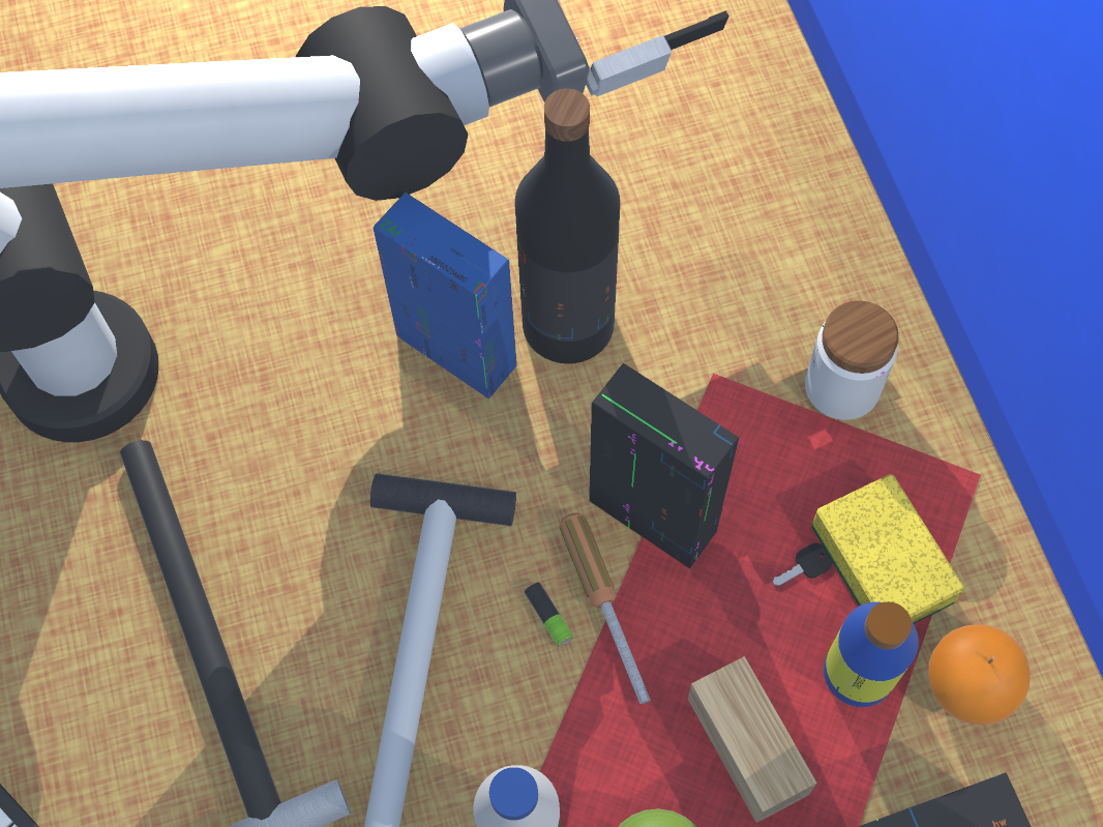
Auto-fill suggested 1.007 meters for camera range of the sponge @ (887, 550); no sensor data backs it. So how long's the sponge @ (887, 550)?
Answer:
0.108 meters
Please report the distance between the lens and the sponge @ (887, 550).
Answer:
1.189 meters
